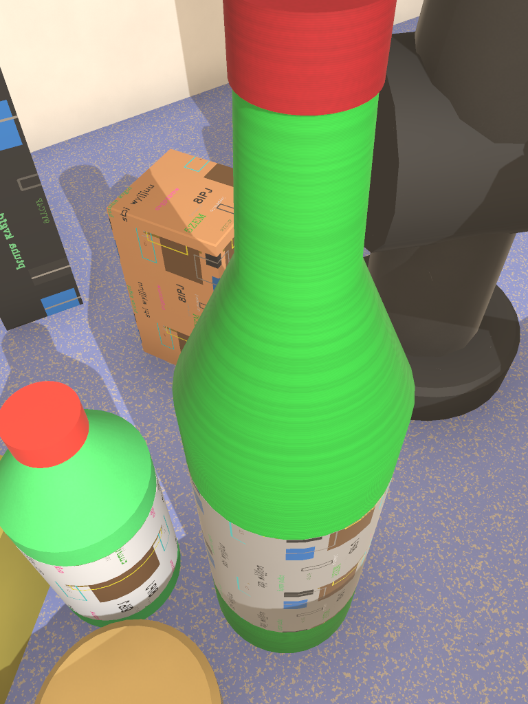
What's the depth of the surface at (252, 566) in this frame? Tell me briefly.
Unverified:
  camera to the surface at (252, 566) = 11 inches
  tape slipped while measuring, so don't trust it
9 inches, roughly.
